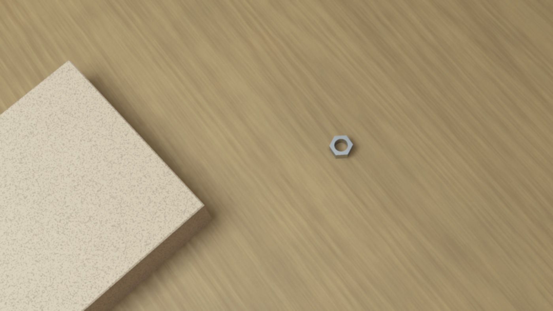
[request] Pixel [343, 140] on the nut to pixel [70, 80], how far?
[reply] 6.9 inches
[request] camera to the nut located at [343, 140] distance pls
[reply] 20.5 inches
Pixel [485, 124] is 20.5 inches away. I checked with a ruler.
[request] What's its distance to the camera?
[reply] 20.5 inches
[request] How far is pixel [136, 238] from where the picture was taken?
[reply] 18.9 inches
